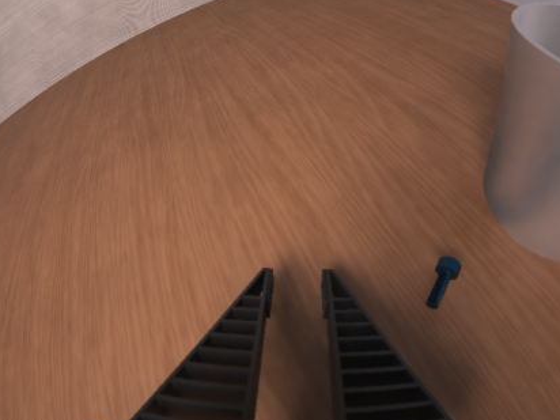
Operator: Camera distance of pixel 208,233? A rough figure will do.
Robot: 19 cm
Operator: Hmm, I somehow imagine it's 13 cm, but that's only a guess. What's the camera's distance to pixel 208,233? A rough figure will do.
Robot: 19 cm
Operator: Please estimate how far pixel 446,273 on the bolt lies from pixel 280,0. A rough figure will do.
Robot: 49 cm
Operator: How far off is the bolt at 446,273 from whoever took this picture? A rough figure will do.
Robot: 13 cm
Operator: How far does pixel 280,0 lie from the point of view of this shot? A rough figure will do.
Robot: 46 cm
